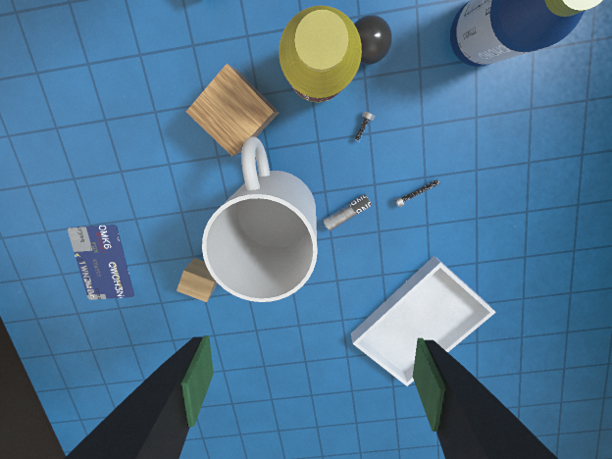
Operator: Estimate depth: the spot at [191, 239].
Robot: about 37.5 centimetres
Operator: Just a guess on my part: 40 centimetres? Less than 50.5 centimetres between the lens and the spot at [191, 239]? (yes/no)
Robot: yes
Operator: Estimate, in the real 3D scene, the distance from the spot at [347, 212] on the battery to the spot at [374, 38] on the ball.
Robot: about 15.2 centimetres
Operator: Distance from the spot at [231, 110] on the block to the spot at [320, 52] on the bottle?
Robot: about 11.2 centimetres
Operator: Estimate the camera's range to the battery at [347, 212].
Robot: about 34.8 centimetres
